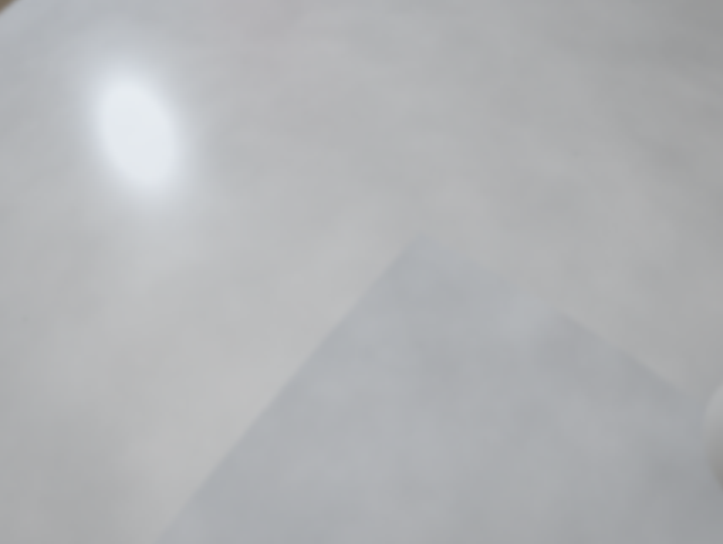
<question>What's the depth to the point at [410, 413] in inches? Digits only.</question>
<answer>8.4</answer>
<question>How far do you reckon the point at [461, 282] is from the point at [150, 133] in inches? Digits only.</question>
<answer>7.4</answer>
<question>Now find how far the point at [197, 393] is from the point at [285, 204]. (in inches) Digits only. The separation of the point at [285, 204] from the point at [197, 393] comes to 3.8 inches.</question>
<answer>3.8</answer>
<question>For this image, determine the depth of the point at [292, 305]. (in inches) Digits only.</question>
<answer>9.5</answer>
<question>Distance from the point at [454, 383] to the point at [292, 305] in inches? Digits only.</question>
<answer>2.8</answer>
